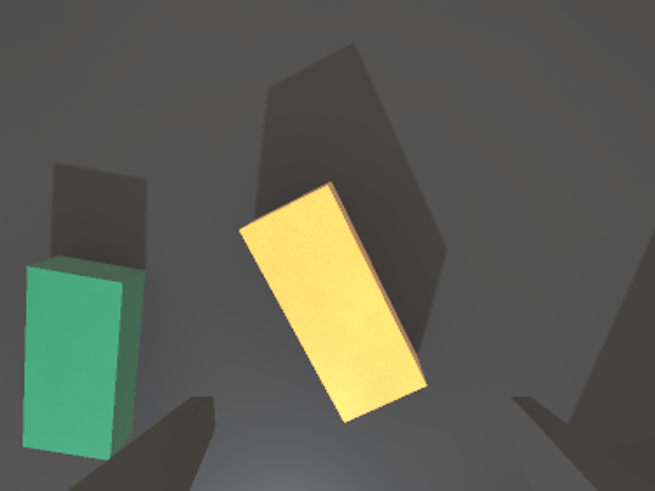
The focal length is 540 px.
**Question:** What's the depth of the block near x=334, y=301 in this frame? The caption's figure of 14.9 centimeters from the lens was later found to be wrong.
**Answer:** Roughly 18.4 centimeters.

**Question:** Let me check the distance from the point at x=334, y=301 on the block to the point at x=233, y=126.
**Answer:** Roughly 7.5 centimeters.

